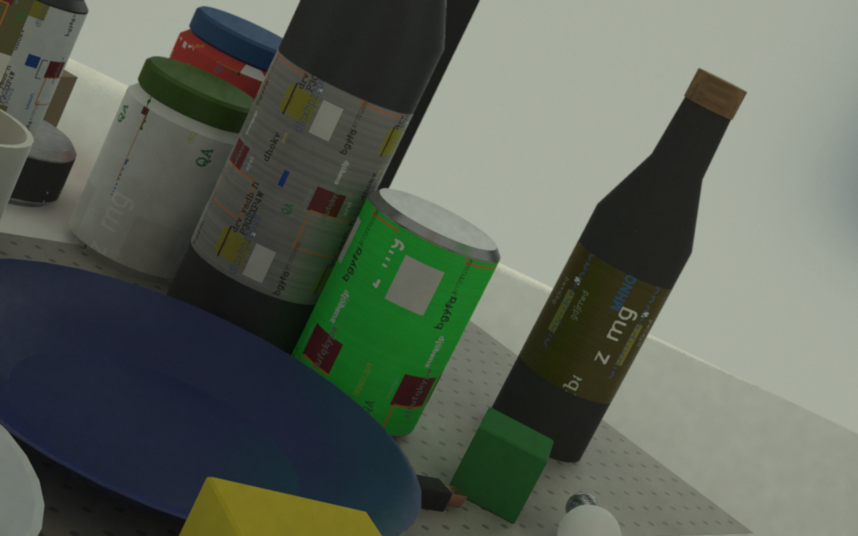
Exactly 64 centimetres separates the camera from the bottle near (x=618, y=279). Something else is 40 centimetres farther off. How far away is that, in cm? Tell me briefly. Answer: That would be 104 centimetres.
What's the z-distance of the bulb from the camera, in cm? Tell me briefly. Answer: The depth is 55 centimetres.
